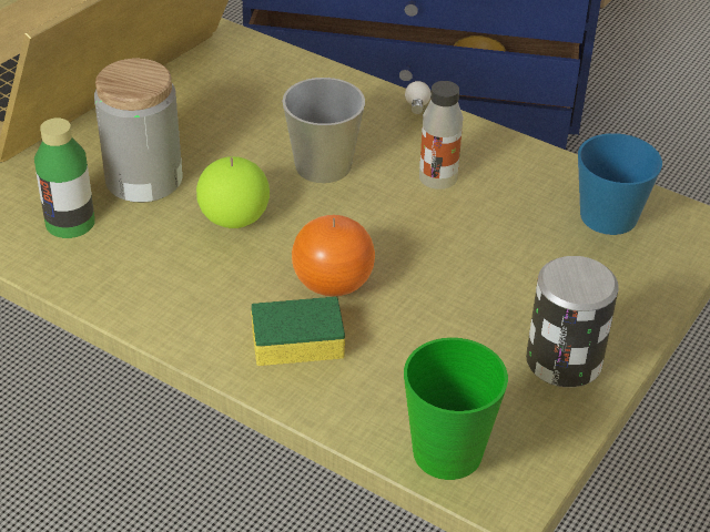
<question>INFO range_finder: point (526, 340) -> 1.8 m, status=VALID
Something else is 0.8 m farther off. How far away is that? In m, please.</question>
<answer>2.6</answer>
